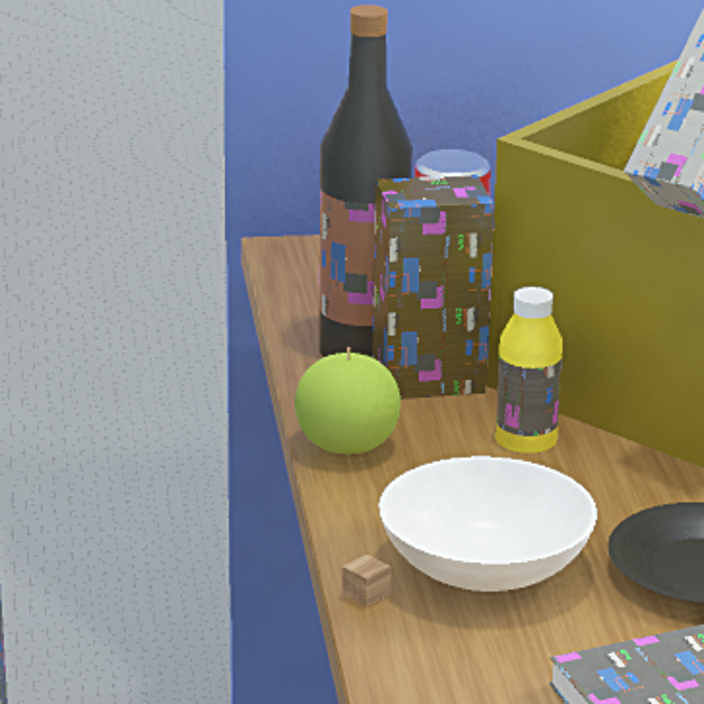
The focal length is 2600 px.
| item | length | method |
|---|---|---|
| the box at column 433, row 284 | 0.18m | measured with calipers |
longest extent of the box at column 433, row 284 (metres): 0.18
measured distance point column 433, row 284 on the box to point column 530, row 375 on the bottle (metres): 0.12
